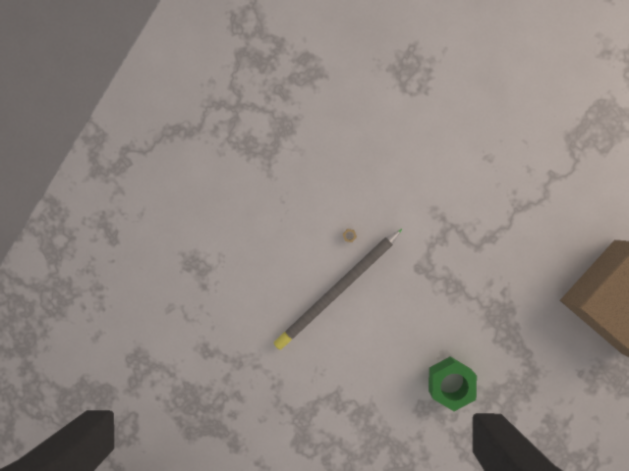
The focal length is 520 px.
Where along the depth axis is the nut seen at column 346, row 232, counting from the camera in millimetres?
390
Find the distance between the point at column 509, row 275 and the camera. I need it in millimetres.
392
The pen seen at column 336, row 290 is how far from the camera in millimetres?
389
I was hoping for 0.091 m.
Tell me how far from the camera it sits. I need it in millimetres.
389
